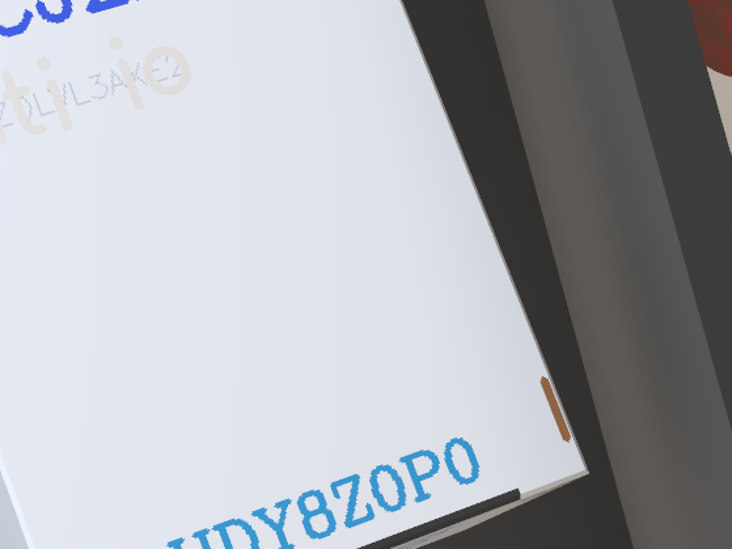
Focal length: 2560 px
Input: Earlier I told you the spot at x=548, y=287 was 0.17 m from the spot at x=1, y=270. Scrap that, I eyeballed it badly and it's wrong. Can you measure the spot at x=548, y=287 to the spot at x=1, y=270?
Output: Roughly 0.192 m
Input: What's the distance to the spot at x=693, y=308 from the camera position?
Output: Roughly 0.418 m
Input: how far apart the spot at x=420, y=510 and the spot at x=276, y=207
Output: Roughly 0.057 m
